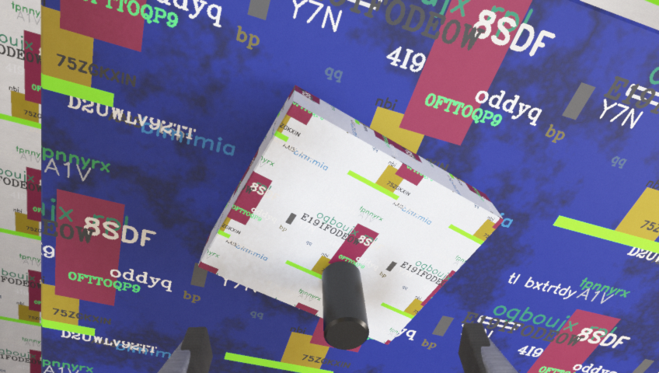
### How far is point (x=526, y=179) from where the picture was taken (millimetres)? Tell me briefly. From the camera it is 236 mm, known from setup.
It's 236 millimetres away.

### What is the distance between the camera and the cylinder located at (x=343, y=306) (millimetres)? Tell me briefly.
That's 194 millimetres.

